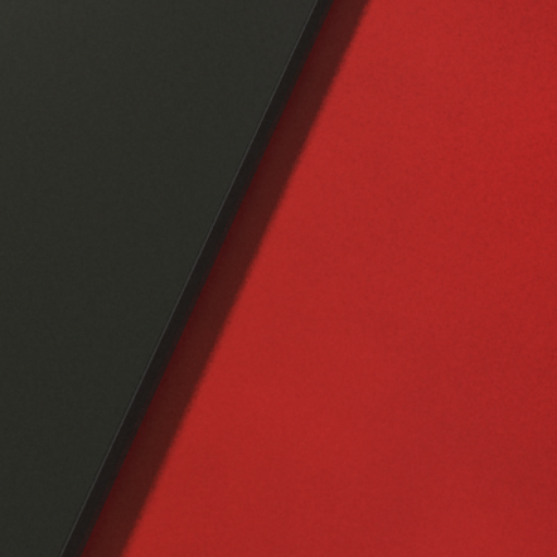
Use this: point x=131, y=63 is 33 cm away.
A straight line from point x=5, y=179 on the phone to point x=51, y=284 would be 2.3 cm long.
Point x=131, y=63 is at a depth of 33 cm.
